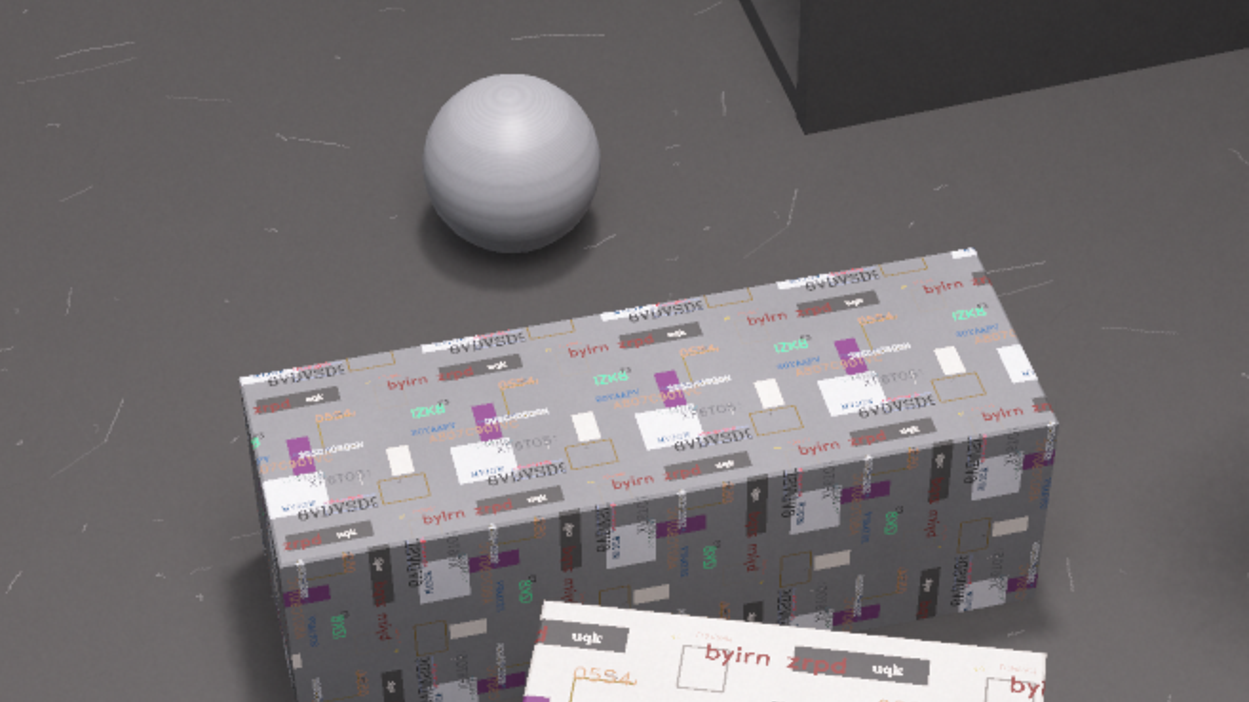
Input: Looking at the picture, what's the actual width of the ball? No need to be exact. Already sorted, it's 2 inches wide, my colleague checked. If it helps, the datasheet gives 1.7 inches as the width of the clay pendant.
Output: 2 inches.
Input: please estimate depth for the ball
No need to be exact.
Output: ~33 inches.
